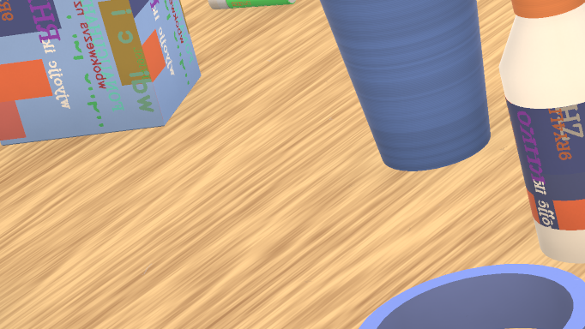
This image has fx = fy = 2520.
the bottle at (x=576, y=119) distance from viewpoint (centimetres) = 98
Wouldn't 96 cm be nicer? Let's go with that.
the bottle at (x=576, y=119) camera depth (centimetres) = 98
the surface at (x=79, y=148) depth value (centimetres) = 126
